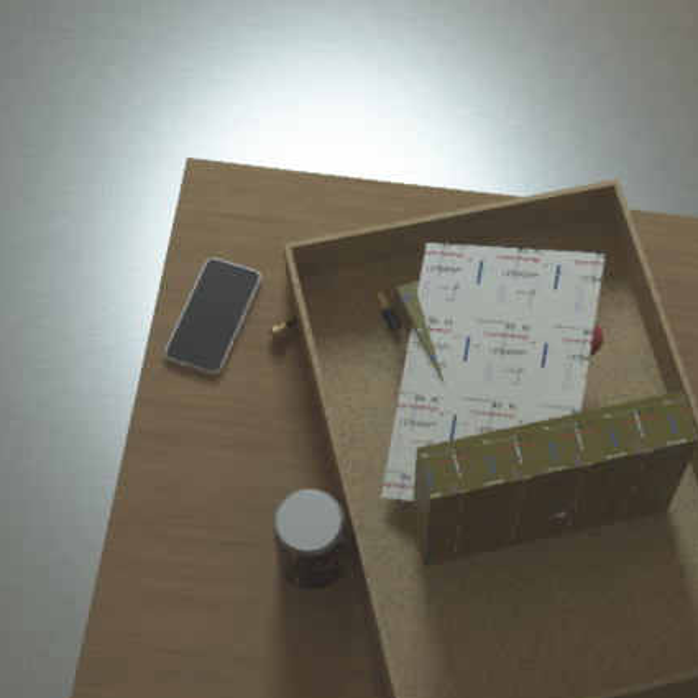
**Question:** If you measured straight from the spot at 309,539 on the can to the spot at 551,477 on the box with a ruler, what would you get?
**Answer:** ~0.26m

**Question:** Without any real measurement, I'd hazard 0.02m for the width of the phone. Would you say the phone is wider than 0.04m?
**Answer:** Yes

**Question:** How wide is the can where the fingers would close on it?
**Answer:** ~0.07m

